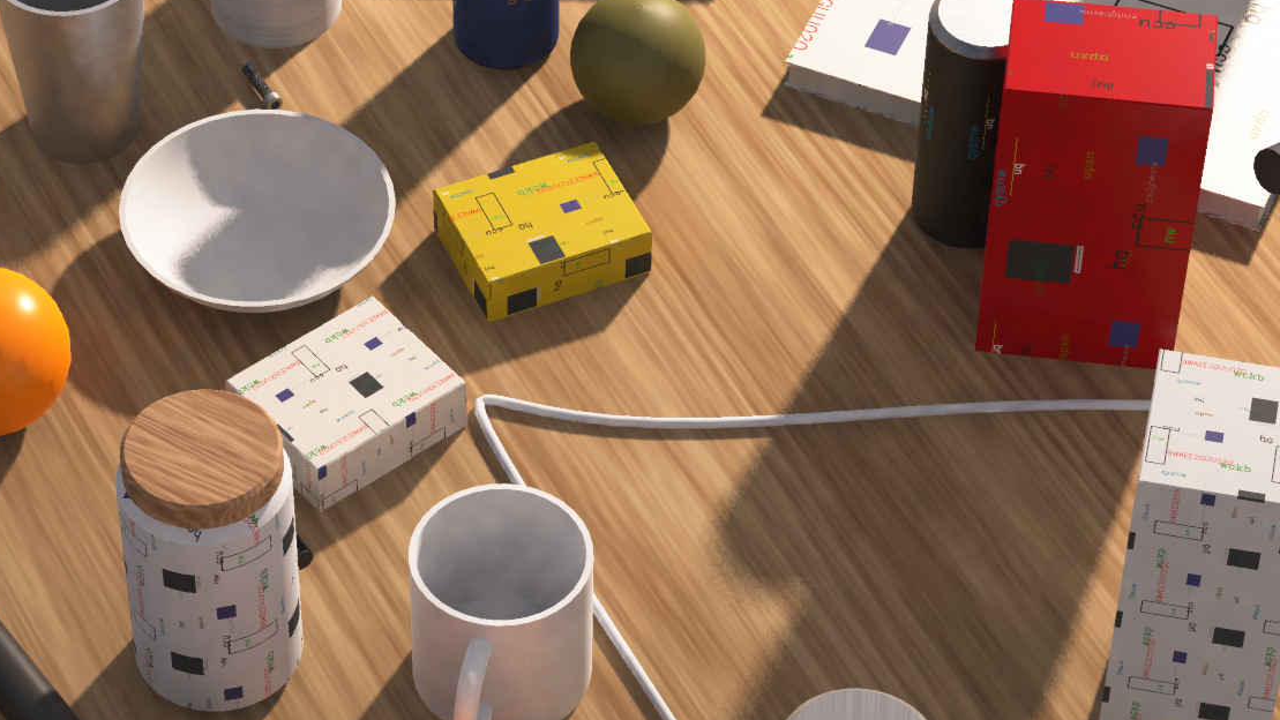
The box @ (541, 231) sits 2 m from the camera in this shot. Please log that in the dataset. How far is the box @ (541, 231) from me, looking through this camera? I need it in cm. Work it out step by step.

Distance from the camera ~ 200.0 cm, as given
There's nothing to calculate: the depth is 200.0 cm.
